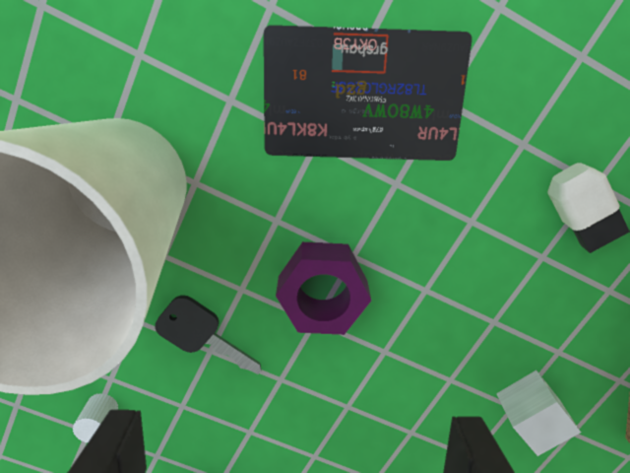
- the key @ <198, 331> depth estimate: 25.9 centimetres
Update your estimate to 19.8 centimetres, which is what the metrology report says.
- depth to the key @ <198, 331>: 19.8 centimetres
